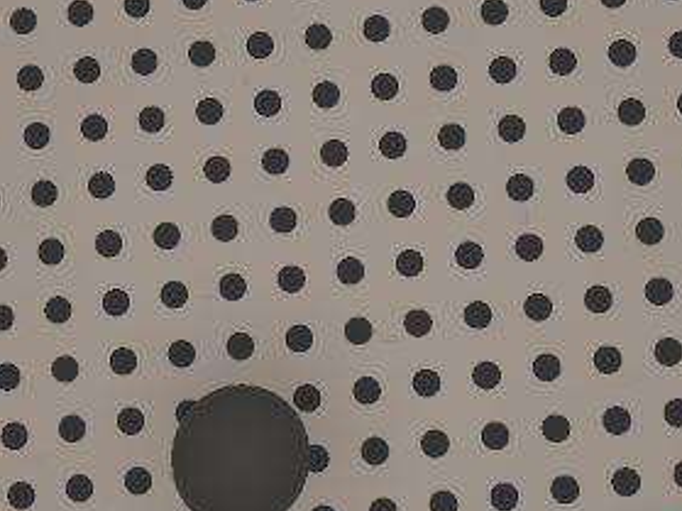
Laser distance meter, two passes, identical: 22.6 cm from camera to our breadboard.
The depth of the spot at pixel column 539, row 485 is 27.5 cm.
